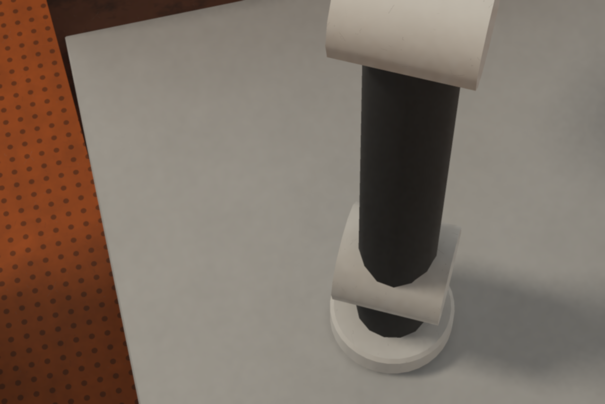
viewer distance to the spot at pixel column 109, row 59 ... 181.5 cm.
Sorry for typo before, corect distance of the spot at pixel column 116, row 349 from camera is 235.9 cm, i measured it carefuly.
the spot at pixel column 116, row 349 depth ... 235.9 cm.
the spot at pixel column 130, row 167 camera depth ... 174.3 cm.
